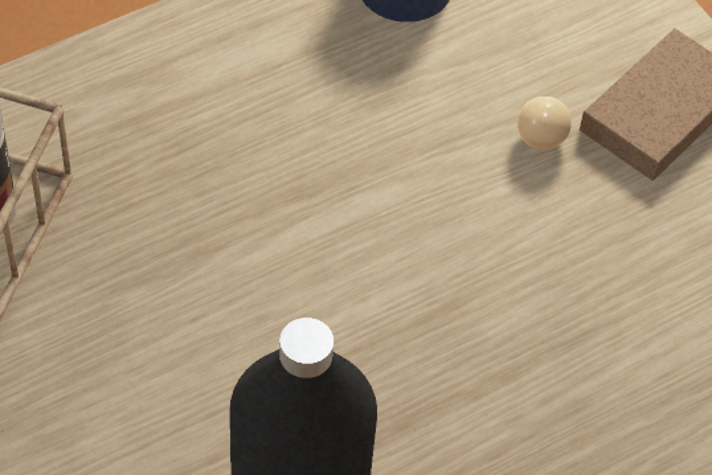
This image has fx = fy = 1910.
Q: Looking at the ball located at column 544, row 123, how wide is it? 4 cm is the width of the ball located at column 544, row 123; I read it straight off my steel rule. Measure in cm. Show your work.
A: Actual size ≈ 4.0 cm (your figure)
Answer: 4.0 cm
